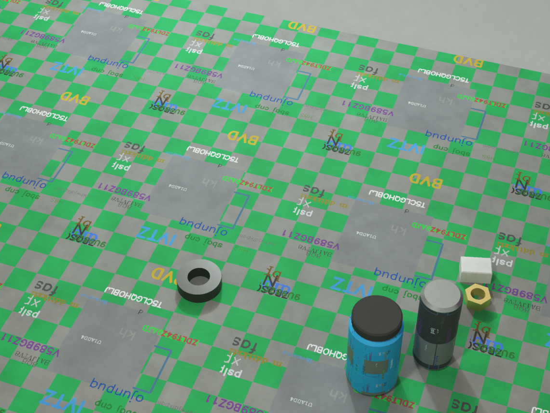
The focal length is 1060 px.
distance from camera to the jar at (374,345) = 4.2 ft
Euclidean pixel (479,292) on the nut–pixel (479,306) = 0.1 ft
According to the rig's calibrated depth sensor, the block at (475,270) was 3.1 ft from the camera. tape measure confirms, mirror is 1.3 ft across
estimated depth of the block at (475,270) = 3.1 ft
